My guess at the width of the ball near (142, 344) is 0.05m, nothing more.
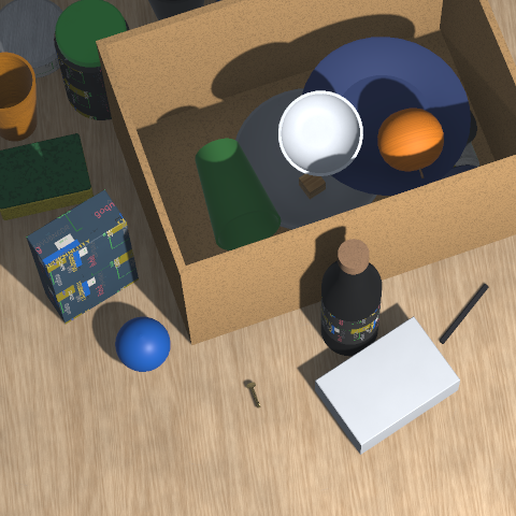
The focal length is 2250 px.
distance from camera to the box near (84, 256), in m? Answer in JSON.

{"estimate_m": 2.21}

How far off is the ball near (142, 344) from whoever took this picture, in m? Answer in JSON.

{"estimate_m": 2.28}

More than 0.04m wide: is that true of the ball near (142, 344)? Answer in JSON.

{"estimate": true}

